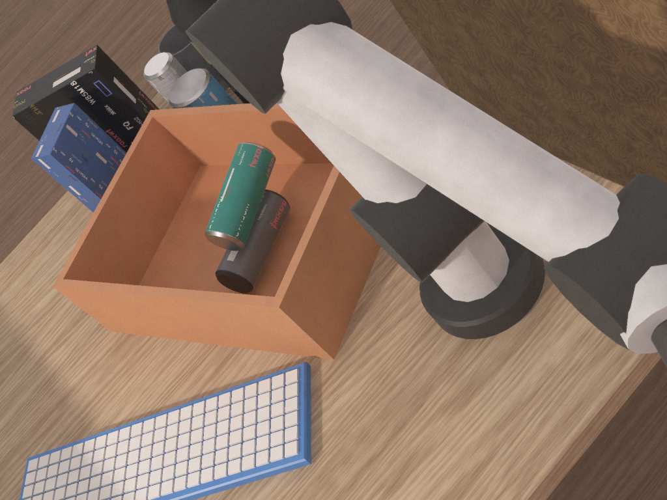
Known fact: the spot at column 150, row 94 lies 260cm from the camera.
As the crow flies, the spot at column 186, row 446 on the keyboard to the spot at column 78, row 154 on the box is 36.8cm.
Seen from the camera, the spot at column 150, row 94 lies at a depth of 260cm.
